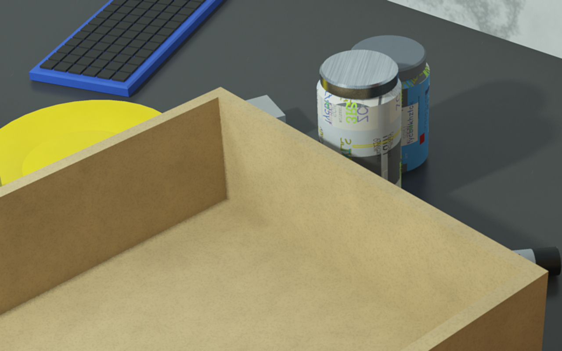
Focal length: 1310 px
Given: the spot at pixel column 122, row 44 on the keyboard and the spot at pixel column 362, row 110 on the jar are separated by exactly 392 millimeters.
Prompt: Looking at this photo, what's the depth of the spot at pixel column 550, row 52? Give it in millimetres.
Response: 1283

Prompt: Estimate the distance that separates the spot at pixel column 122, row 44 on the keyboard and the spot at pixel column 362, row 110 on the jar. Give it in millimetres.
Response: 392

